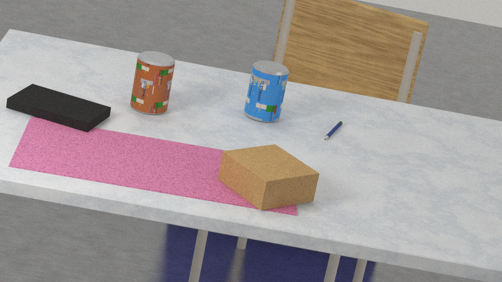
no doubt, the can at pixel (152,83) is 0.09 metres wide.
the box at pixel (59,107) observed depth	2.97 metres
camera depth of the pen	3.21 metres
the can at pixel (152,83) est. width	0.09 metres
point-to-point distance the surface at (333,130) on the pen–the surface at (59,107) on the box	0.69 metres
